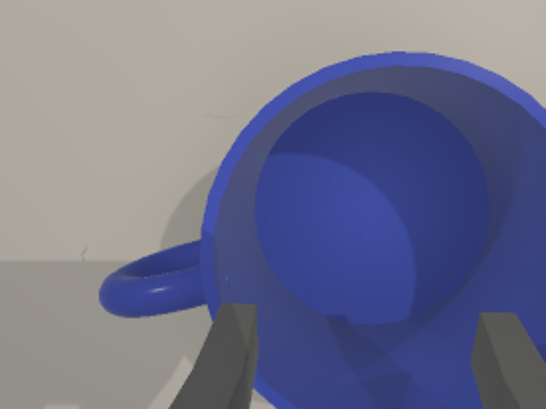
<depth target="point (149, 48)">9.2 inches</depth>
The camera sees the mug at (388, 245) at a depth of 9.1 inches.
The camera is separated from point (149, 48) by 9.2 inches.
